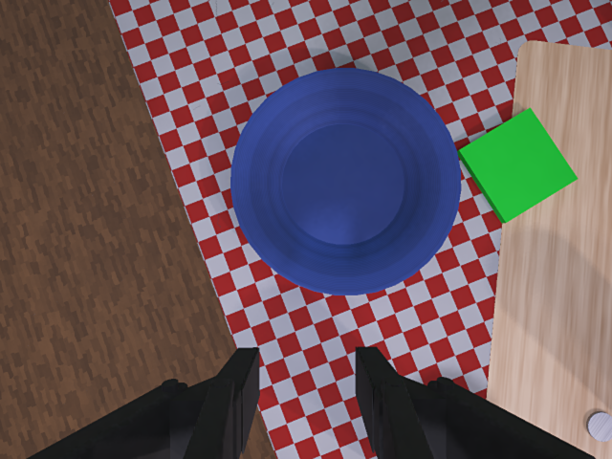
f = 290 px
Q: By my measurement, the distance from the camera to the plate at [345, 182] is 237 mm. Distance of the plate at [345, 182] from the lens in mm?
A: 237 mm
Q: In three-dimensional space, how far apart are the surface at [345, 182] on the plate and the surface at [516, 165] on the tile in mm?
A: approximately 139 mm
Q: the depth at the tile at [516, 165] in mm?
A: approximately 236 mm
